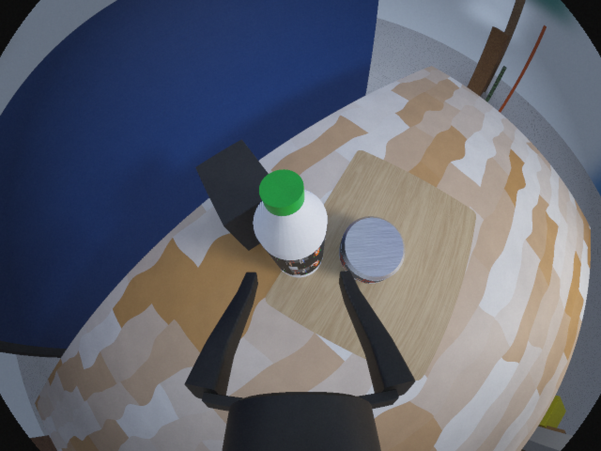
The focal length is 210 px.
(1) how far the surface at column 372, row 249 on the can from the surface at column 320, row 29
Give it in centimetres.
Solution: Somewhere around 66.4 centimeters.
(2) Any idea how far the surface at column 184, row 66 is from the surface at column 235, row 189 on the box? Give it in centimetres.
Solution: ~37.5 centimeters
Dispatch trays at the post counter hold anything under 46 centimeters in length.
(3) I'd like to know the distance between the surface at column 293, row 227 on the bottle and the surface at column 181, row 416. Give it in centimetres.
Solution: Just about 34.4 centimeters.
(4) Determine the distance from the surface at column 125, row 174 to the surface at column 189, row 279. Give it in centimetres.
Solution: approx 36.8 centimeters
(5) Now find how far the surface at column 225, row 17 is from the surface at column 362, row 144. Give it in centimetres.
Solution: About 42.3 centimeters apart.
